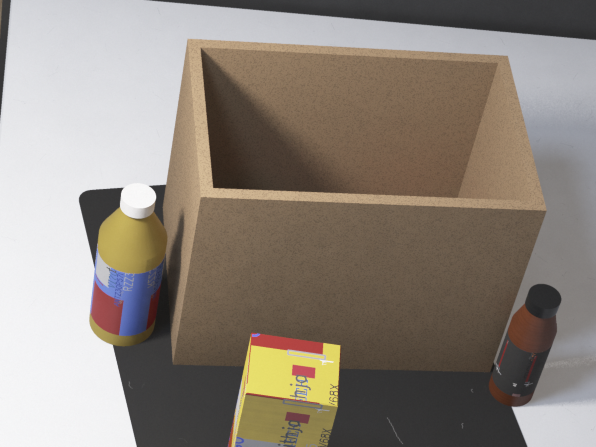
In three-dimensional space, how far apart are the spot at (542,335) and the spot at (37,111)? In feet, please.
The distance is about 1.9 feet.
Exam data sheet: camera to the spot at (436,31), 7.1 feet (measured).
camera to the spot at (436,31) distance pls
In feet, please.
Based on your figure, 7.1 feet.
